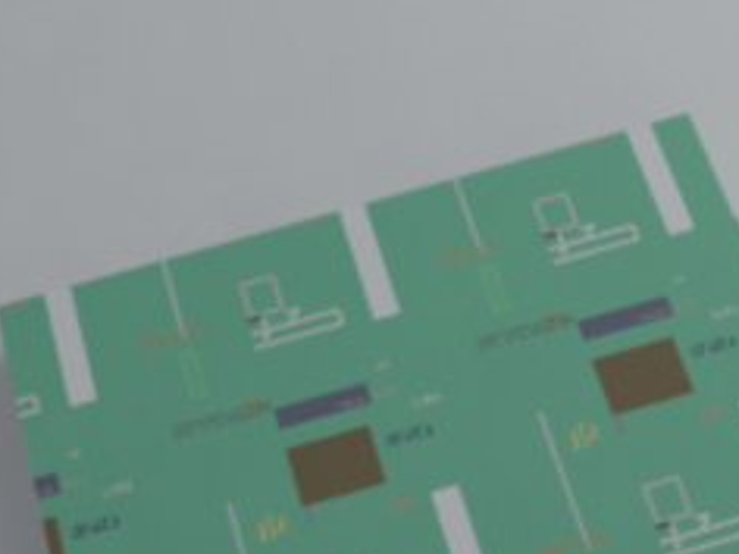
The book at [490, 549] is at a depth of 21.5 cm.
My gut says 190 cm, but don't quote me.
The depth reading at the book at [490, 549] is 21.5 cm.
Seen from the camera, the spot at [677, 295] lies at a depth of 23.3 cm.
